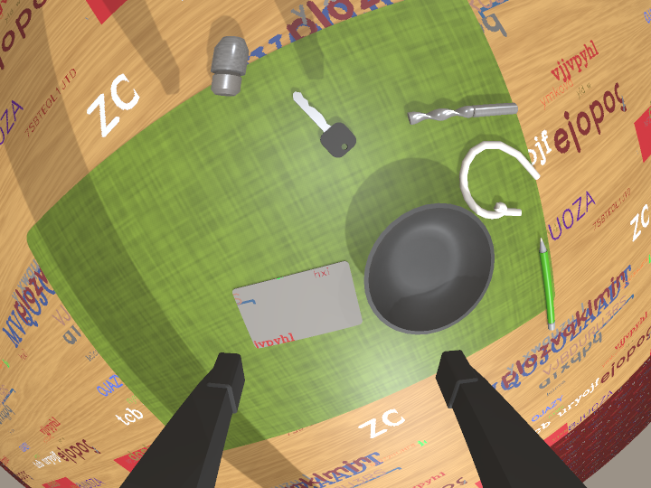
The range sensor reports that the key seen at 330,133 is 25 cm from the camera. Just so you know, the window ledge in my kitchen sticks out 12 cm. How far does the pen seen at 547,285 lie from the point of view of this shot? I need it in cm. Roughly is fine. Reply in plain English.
31 cm from the camera.
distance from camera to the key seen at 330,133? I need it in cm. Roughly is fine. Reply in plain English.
It's 25 cm, as stated.
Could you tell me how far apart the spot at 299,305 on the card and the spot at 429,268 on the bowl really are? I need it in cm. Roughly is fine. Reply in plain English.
13 cm
